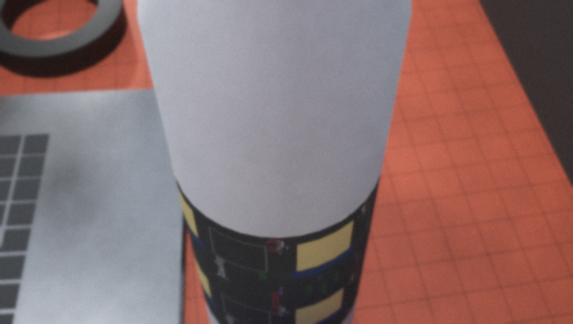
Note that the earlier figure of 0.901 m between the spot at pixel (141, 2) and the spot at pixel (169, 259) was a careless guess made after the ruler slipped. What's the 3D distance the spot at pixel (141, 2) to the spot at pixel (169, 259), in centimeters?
Estimated: 22.6 centimetres.
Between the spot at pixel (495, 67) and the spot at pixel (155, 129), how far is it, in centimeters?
~26.5 centimetres
